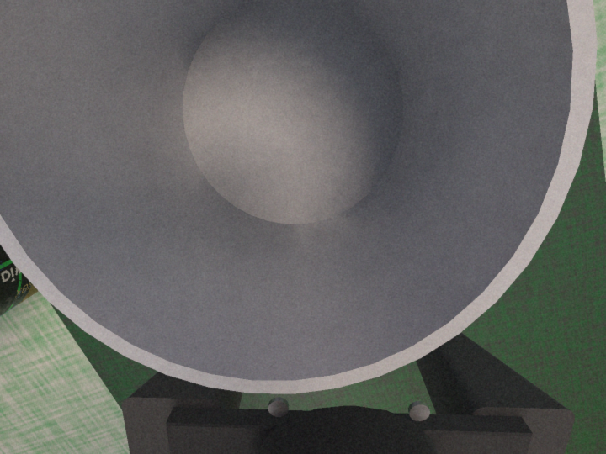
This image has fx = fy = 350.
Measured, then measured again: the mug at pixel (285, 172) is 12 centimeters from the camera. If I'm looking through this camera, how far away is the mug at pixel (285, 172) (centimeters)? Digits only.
12

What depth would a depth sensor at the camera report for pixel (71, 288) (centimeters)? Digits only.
5

